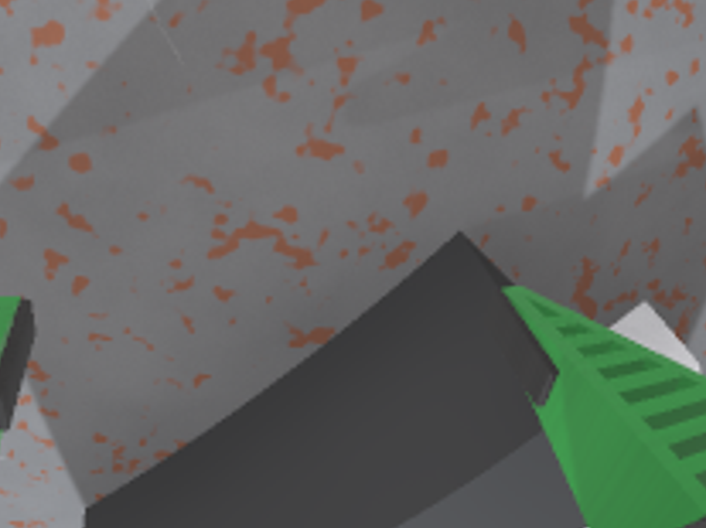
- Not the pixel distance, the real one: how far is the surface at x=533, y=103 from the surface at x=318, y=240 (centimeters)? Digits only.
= 6
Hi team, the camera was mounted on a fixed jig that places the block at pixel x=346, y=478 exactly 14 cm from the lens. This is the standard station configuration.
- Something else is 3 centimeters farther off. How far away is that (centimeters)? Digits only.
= 17
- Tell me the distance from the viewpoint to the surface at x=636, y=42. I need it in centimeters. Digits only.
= 14.5
